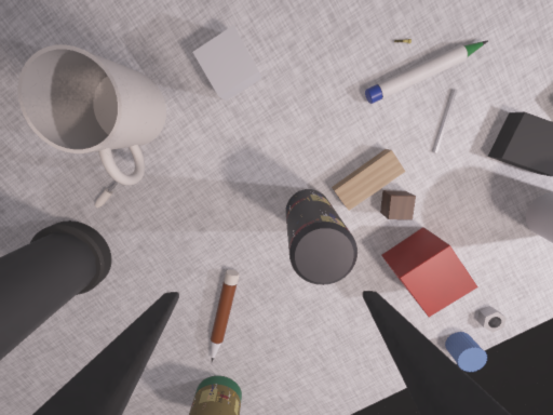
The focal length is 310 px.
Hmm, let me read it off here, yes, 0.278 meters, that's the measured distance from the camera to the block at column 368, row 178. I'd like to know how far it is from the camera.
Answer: 0.278 meters
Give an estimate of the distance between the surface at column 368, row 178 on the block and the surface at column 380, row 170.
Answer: 0.013 meters
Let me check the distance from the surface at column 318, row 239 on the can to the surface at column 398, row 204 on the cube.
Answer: 0.123 meters
